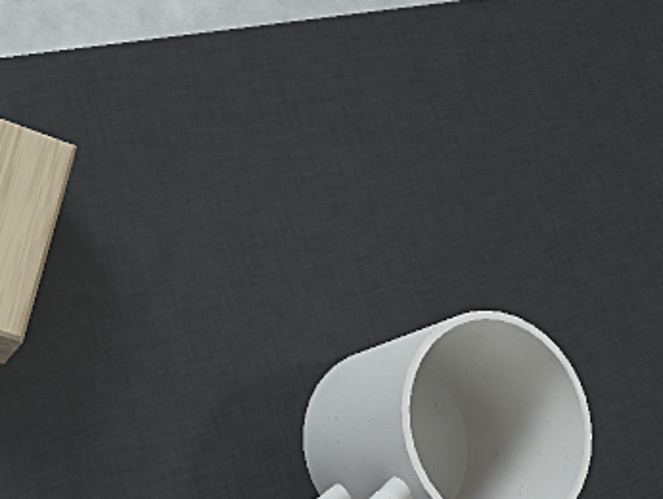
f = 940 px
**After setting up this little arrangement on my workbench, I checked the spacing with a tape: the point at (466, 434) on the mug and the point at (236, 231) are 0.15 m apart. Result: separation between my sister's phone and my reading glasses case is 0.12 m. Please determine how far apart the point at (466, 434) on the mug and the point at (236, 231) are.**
0.15 m

